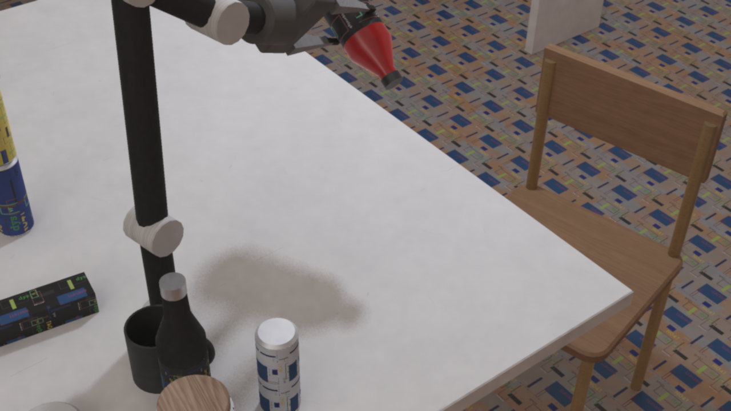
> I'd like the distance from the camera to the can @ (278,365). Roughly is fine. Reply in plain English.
120 cm from the camera.
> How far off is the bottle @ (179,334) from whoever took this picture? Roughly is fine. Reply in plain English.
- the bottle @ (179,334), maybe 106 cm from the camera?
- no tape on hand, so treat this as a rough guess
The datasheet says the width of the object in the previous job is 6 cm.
116 cm or so.
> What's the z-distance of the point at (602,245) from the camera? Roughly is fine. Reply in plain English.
Depth: 228 cm.
